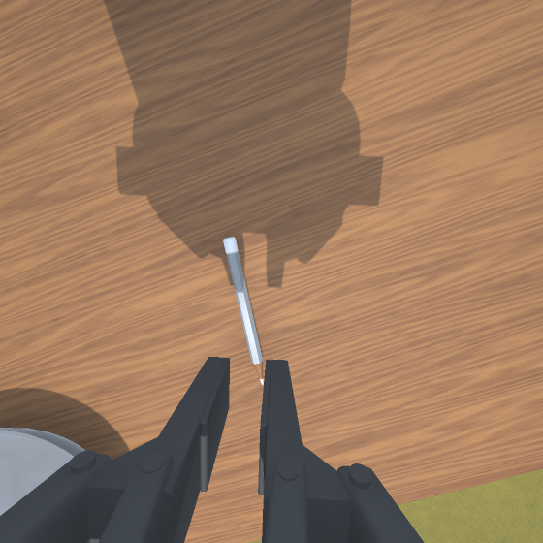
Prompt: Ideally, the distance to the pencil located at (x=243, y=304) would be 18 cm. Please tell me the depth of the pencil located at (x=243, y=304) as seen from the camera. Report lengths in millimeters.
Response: 192

